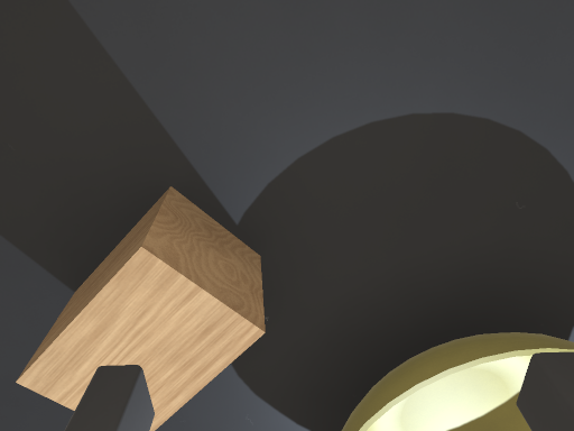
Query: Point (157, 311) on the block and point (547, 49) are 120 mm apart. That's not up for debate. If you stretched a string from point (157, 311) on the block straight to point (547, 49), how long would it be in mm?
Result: 120 mm
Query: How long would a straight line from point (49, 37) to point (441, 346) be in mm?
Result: 139 mm
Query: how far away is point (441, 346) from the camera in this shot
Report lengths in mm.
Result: 128 mm
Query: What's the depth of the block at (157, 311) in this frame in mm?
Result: 88 mm
